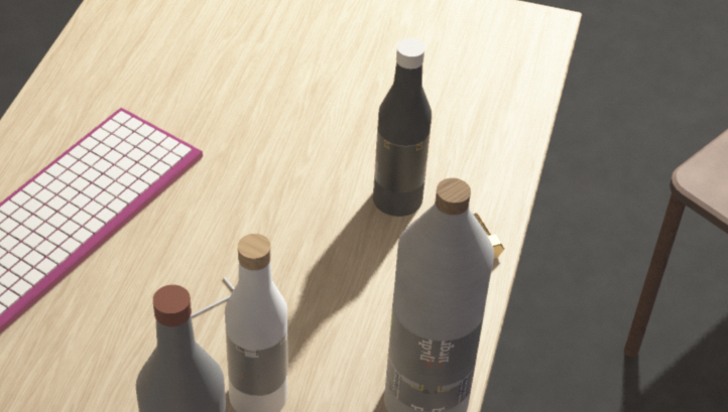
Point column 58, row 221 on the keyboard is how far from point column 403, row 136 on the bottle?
40.2 centimetres

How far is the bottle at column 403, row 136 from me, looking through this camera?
144.1 centimetres

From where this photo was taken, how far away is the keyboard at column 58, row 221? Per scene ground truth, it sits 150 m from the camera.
That 150 m doesn't fit this picture. I'd estimate 148.4 centimetres.

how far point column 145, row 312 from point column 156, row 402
32.6 centimetres

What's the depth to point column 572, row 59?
306.8 centimetres

